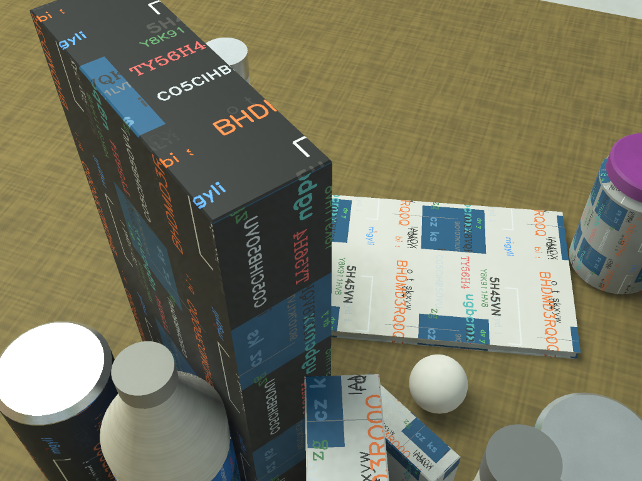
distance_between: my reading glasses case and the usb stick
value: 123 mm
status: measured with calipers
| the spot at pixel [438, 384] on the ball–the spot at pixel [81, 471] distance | 249 mm |
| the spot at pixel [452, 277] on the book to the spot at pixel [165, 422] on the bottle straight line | 327 mm |
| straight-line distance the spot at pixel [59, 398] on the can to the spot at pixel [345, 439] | 195 mm |
